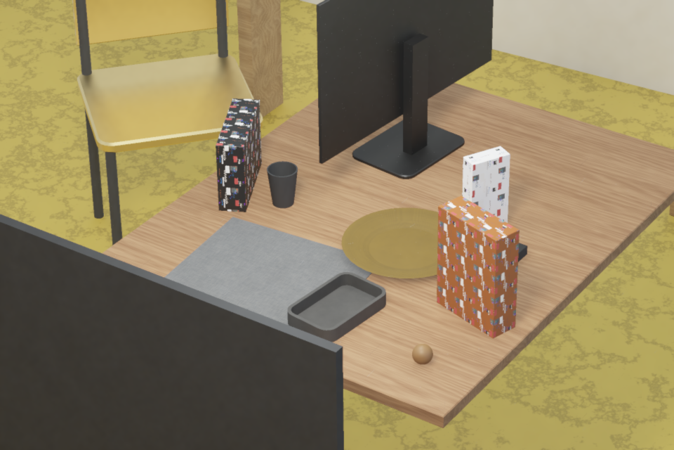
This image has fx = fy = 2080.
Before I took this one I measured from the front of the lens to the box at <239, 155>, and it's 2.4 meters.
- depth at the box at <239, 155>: 2.4 meters
